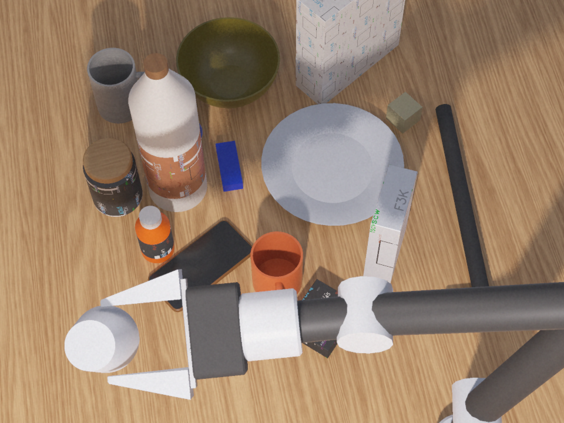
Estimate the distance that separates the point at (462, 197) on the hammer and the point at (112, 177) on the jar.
20 inches.
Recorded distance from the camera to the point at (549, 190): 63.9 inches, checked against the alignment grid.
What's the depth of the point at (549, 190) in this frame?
63.9 inches.
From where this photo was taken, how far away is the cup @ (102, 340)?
43.5 inches.
